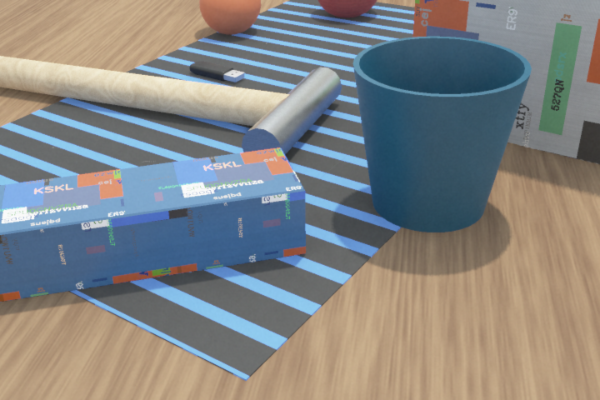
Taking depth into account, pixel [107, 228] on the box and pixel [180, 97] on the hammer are 19 cm apart.
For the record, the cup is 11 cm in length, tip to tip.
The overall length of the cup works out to 11 cm.
